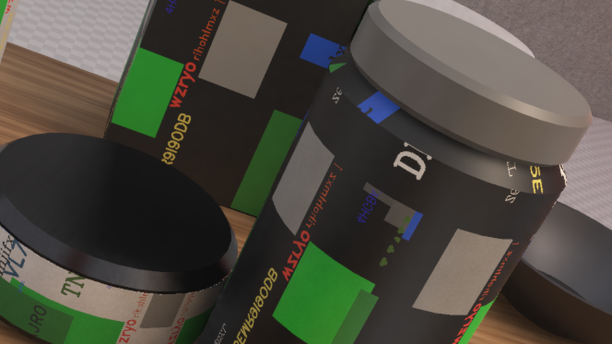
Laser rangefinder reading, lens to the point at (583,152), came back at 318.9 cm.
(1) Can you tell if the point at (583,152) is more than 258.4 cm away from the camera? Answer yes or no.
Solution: yes
